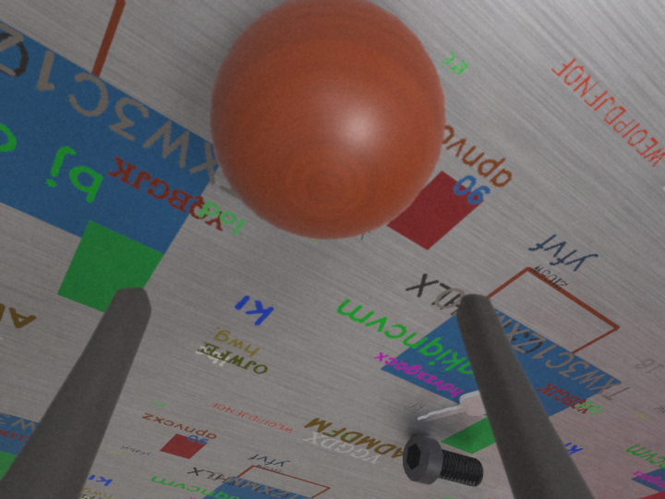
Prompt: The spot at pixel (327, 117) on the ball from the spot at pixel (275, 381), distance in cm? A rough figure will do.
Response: 21 centimeters

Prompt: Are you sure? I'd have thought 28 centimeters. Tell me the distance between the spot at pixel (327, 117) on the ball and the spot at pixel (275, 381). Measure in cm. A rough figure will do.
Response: 21 centimeters

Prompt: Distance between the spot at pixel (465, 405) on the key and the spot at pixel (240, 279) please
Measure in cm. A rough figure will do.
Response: 17 centimeters

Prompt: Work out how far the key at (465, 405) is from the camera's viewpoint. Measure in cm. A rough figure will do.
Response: 29 centimeters

